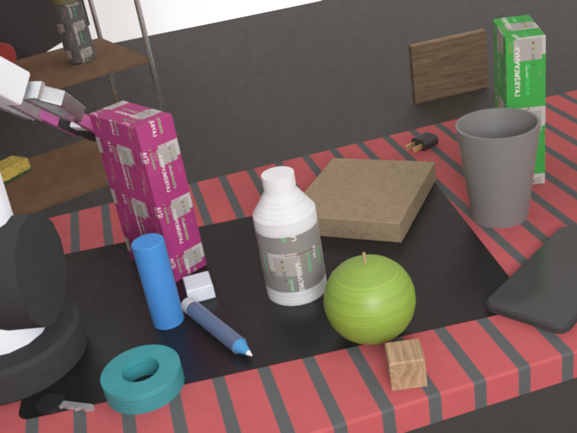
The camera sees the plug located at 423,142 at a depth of 0.99 metres.
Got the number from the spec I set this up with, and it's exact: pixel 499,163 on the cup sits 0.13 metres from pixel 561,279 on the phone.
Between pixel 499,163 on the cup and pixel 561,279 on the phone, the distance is 0.13 metres.
